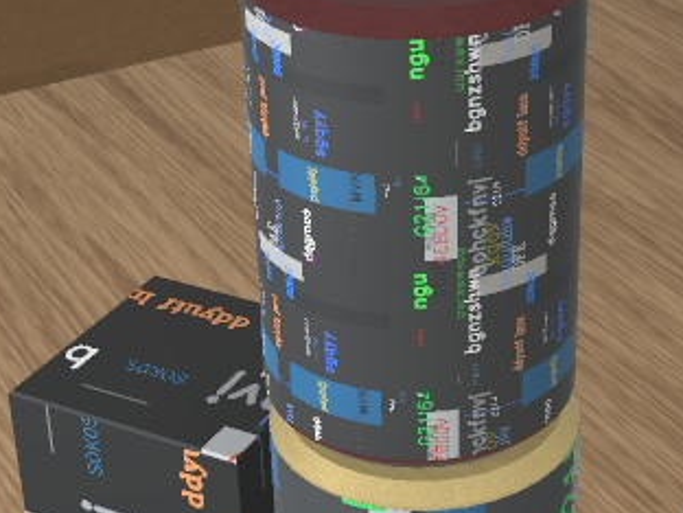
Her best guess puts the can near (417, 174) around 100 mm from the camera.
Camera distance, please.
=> 361 mm
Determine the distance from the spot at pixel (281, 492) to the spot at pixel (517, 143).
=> 110 mm
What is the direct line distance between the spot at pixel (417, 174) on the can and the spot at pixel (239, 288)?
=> 553 mm
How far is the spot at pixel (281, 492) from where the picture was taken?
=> 423 mm
